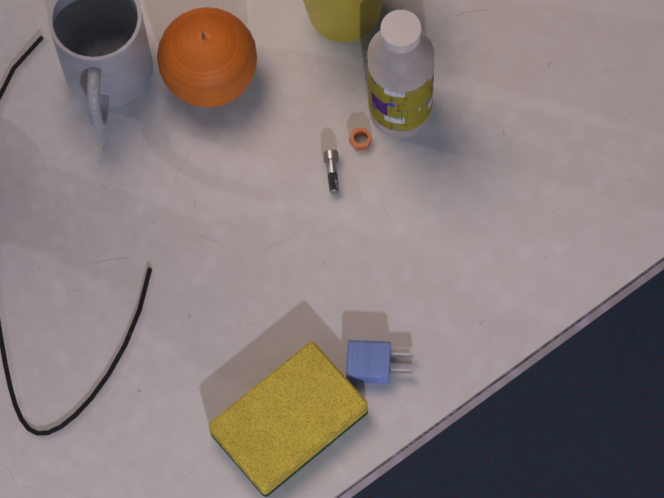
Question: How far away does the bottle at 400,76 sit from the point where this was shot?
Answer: 6.1 feet.

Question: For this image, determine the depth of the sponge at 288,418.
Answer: 6.1 feet.

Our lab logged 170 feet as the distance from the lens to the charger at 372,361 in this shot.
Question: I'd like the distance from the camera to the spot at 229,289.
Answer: 6.3 feet.

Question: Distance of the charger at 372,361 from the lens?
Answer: About 6.2 feet, going by the photo. Is 170 feet a typo?

